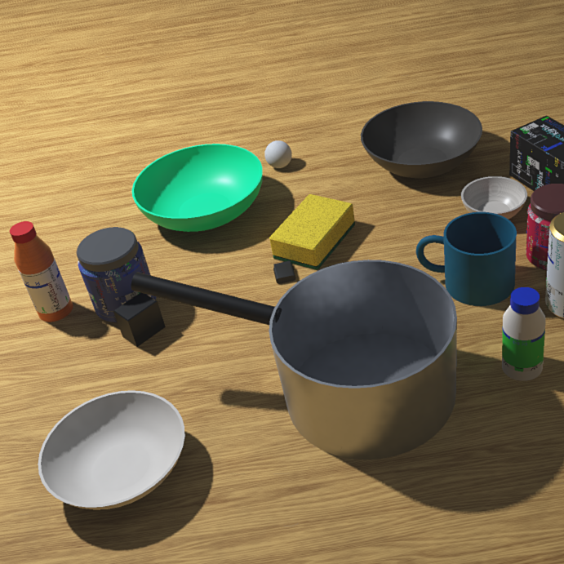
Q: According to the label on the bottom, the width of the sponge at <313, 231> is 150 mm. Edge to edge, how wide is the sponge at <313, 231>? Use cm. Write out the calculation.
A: Real size ≈ 15.0 cm, as given
There's nothing to calculate: the width is 15.0 cm.
